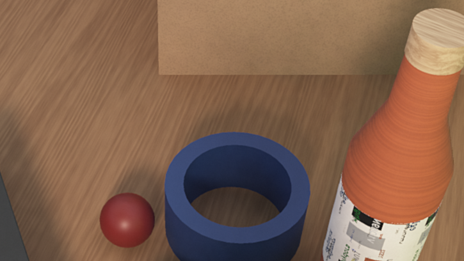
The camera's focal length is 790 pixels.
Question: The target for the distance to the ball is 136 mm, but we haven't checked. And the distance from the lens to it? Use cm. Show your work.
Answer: True size ≈ 3.9 cm
Endpoints: (102, 232), (151, 207)
Size in the image = sqrt((151 - 102)^2 + (232 - 207)^2) = 55 px
Distance = focal length * true size / size in the image = 790 * 3.9 / 55 = 56.0 cm
